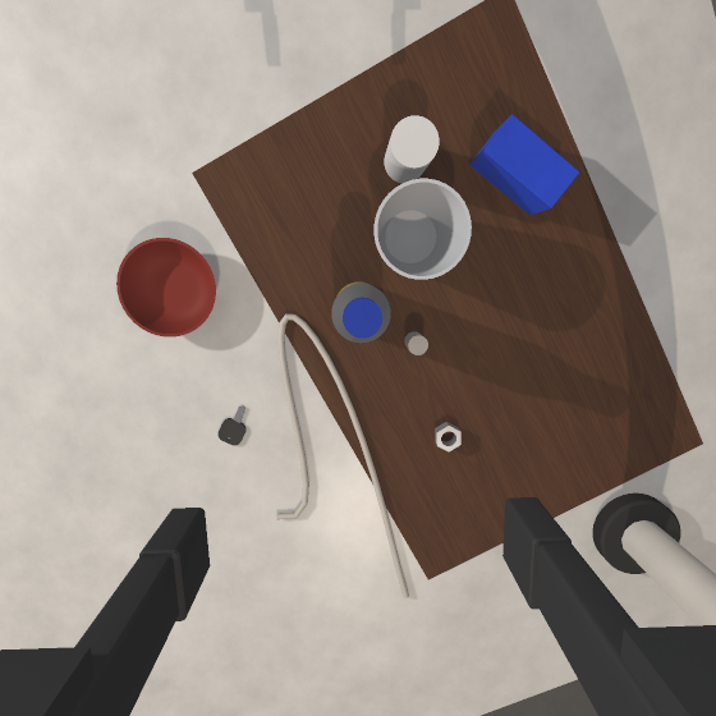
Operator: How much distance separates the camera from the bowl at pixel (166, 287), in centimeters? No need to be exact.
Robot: 47 cm.
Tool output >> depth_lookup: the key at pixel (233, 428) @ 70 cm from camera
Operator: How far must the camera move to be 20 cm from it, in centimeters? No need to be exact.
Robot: 50 cm.
